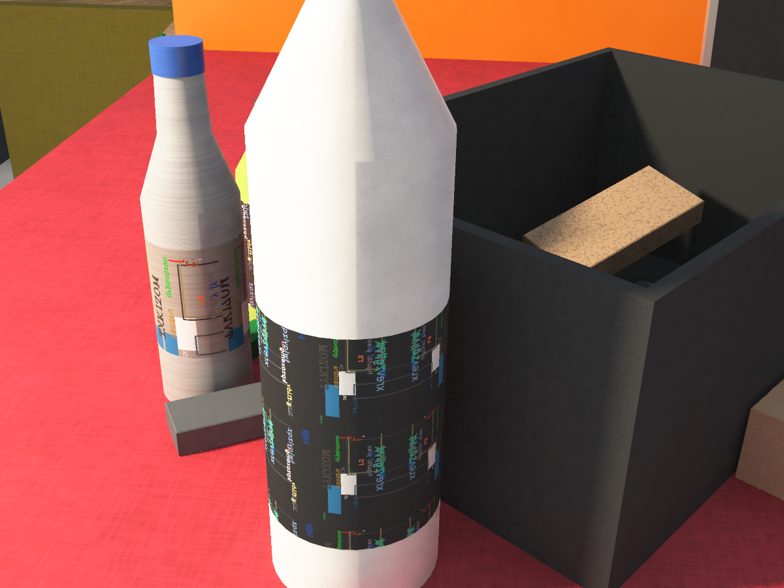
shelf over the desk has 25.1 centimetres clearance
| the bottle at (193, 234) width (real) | 5.8 centimetres |
